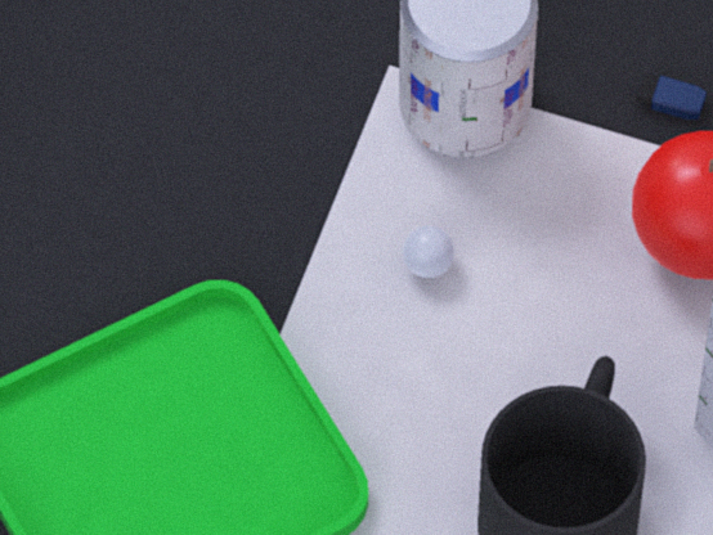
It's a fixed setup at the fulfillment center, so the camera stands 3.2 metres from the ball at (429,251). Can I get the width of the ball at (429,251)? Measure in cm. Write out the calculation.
Depth ≈ 320.0 cm (from the question)
Opposite edges: (403, 251), (453, 251)
Span in pixels = 453 − 403 = 50 px
Focal length ≈ 4380 px
Physical span = depth × span in pixels / focal length = 320.0 × 50 / 4380 = 3.7 cm
